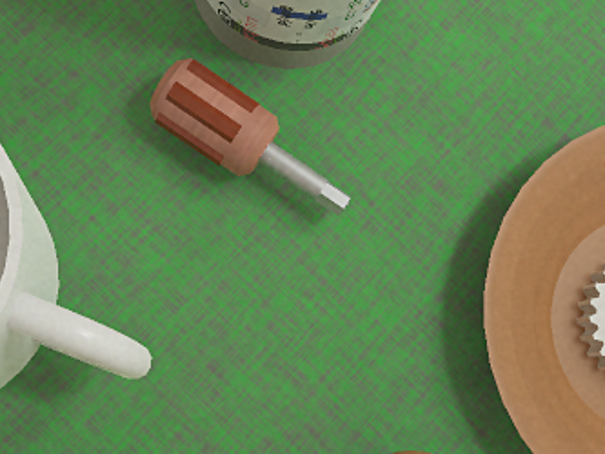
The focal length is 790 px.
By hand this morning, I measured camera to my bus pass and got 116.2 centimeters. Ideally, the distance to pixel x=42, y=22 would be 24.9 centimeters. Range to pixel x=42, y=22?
That's 27.8 centimeters.
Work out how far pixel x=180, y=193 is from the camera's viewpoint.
27.4 centimeters.
